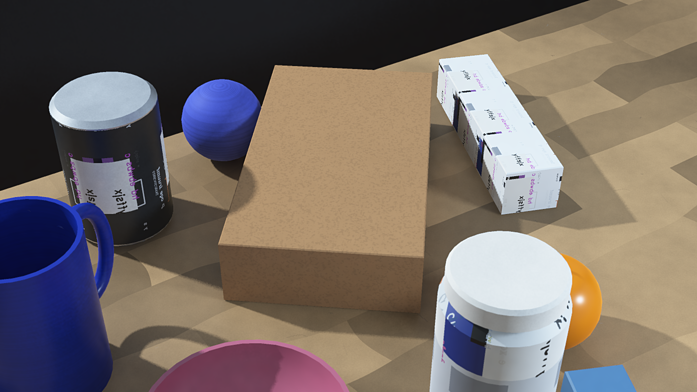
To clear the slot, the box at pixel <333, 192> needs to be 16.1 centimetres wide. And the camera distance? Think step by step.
Actual size ≈ 13.5 cm
Opposite edges: (237, 183), (426, 193)
Apparent size = √((426 - 237)² + (193 - 183)²) = 189 px
Focal length ≈ 940 px
Depth = focal length · actual size / apparent size = 940 · 13.5 / 189 = 67.1 cm
